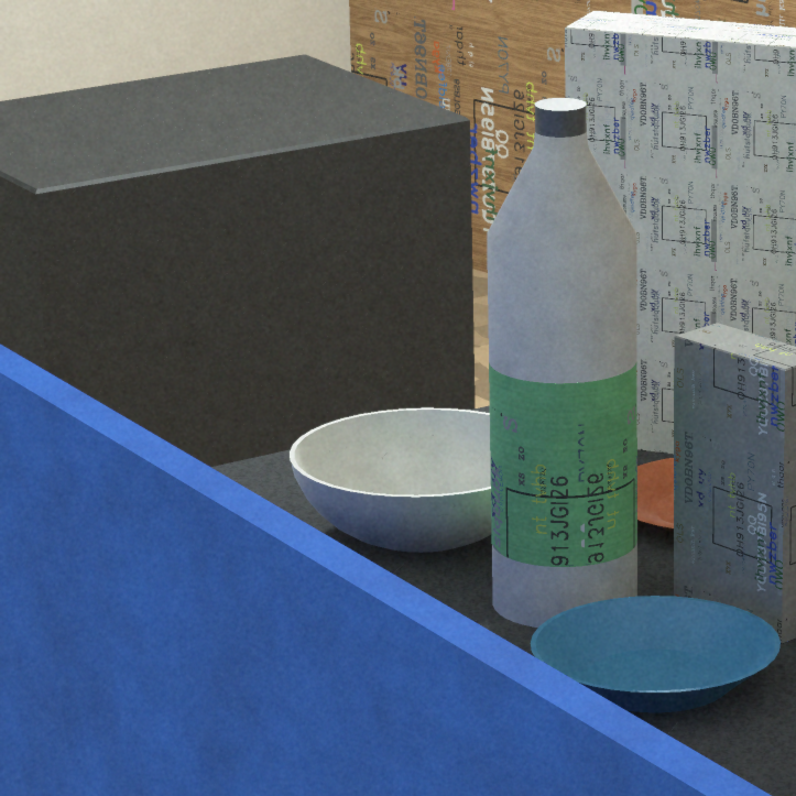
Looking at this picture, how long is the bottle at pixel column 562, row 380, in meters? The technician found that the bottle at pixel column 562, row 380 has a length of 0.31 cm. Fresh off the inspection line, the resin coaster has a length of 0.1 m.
I think there's been a mix-up: it looks like 0.31 m, not 0.31 cm.

